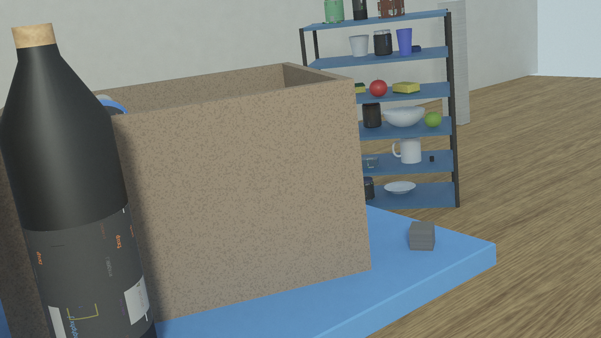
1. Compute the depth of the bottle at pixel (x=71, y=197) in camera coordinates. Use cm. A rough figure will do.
about 46 cm
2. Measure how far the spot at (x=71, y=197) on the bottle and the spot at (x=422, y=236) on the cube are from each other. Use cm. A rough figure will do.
about 41 cm
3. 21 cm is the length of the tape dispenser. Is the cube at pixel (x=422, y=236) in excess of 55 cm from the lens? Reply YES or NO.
YES
